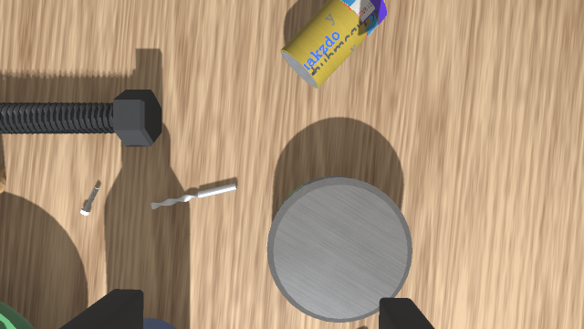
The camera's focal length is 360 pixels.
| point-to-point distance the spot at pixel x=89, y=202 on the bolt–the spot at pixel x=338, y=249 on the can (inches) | 7 |
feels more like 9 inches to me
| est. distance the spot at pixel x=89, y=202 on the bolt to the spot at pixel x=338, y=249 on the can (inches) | 7 |
